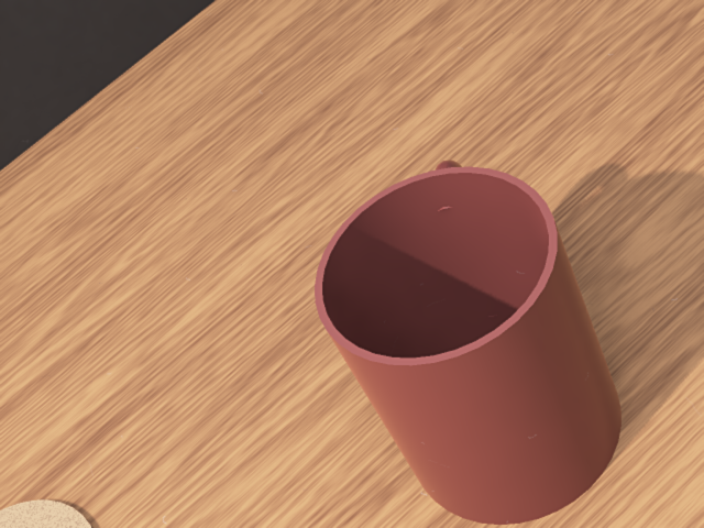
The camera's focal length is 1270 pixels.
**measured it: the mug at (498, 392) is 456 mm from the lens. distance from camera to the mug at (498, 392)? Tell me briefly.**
456 mm.

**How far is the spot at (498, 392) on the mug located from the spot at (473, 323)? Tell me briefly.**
112 mm

